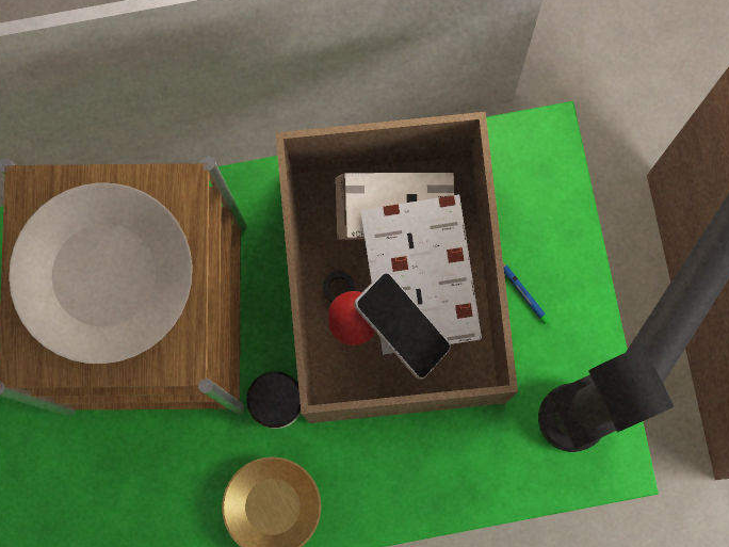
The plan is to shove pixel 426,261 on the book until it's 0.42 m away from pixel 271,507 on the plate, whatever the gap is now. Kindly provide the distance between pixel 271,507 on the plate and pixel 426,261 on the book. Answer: About 0.45 m.
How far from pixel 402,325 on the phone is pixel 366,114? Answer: approx 1 m
